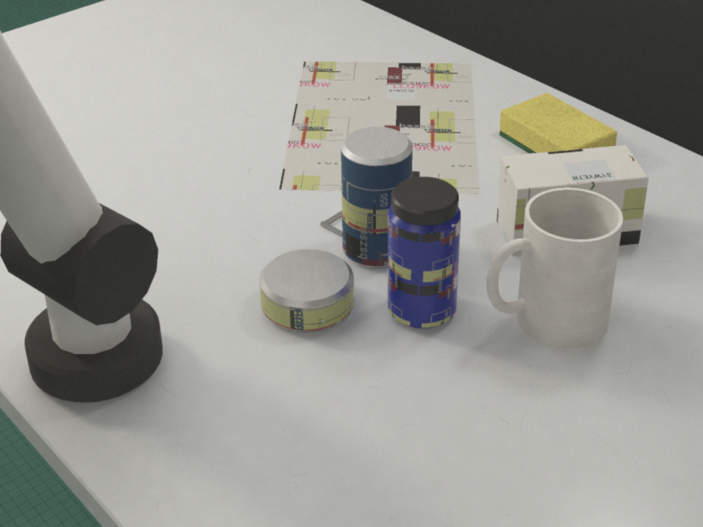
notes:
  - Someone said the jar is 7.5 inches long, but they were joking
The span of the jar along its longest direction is 5.3 inches.
